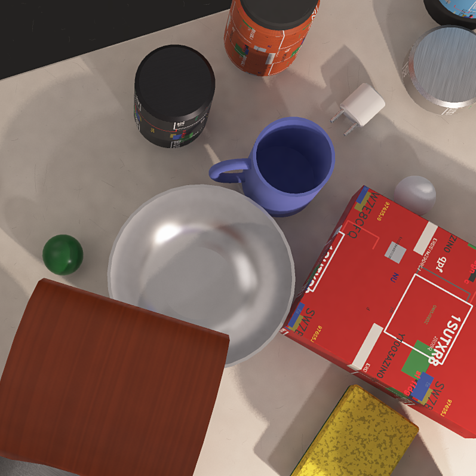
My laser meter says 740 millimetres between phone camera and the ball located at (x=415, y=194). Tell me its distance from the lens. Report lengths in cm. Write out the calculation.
Distance = 74.0 cm (from the question)
Answer: 74.0 cm
